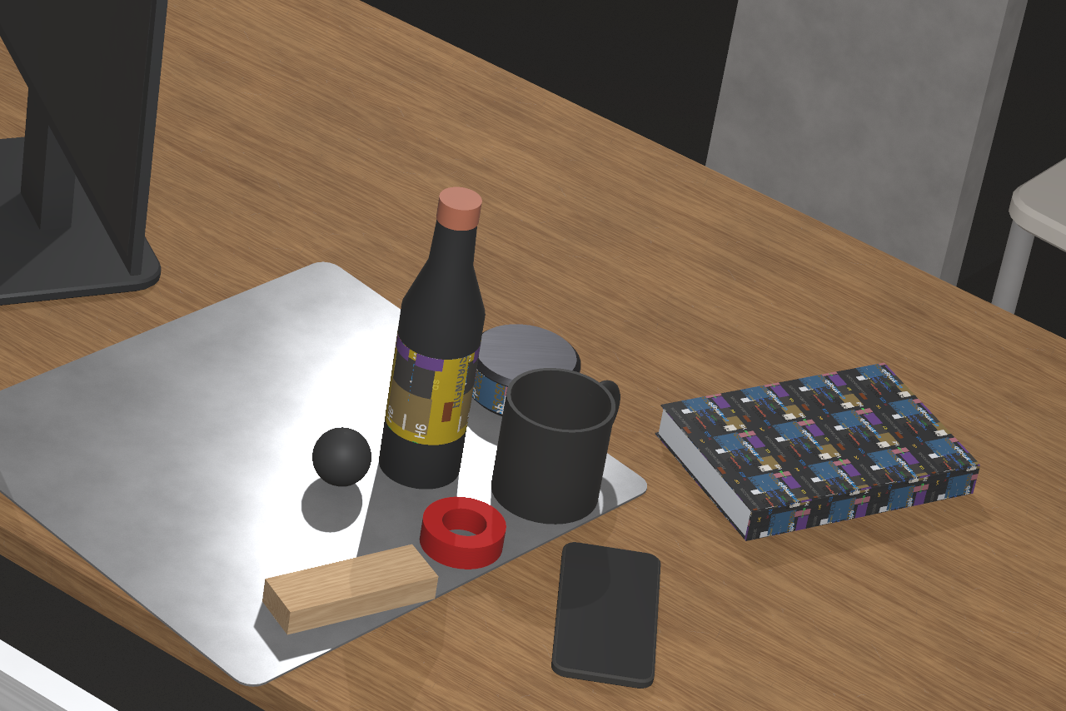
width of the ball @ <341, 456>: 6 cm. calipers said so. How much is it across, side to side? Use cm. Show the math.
True span = 6.0 cm (as stated)
So the width is 6.0 cm.
